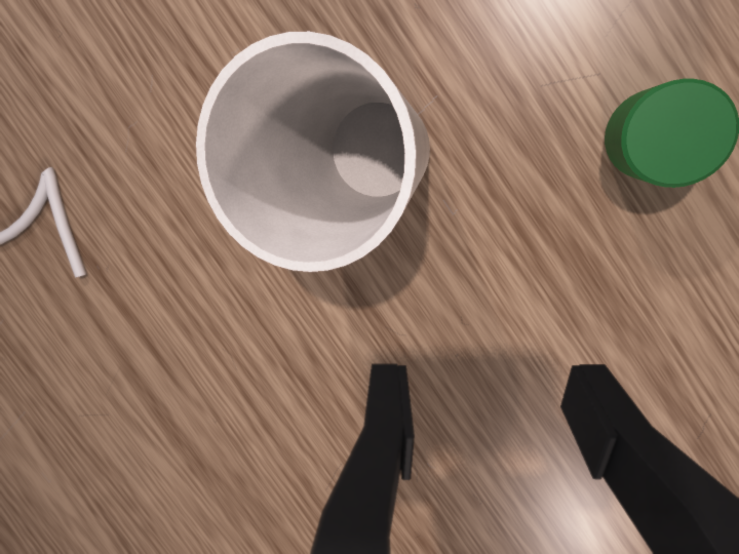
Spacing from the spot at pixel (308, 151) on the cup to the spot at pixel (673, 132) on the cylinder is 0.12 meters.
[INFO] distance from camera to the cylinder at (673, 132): 0.156 meters
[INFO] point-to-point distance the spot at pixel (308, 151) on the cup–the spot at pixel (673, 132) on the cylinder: 0.12 meters
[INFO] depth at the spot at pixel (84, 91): 0.242 meters
